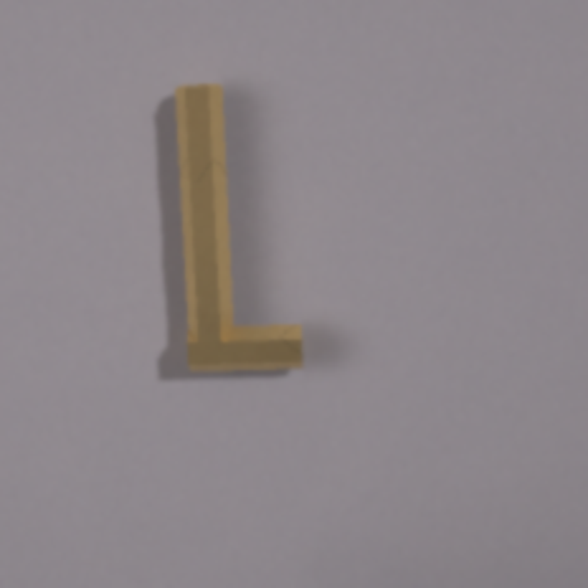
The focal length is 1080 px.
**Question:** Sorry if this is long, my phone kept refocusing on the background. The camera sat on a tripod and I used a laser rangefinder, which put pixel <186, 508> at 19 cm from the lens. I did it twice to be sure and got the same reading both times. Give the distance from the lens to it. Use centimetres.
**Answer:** 19 centimeters.

